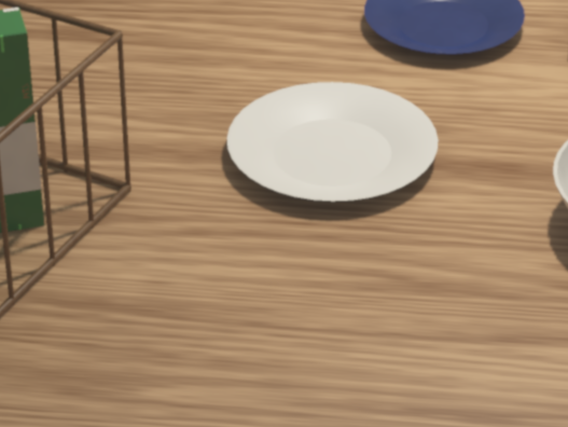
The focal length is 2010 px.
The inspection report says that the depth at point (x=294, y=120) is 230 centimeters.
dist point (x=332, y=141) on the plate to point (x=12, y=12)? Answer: 42 centimeters
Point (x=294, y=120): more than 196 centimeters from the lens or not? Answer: Yes
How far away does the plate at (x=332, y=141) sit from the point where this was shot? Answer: 227 centimeters
